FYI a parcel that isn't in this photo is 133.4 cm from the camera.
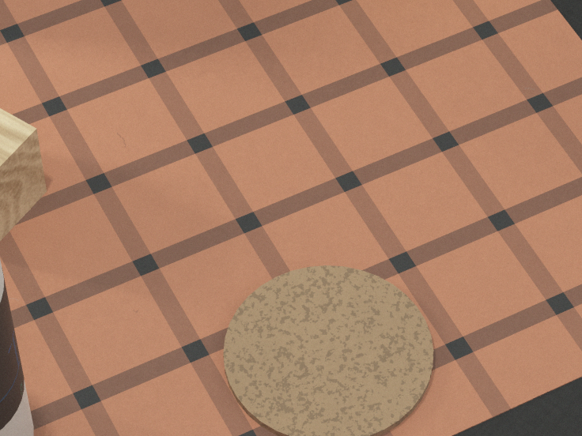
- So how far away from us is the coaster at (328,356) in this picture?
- 94.6 cm
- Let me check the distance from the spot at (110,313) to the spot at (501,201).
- 19.4 cm
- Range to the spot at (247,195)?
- 100.5 cm
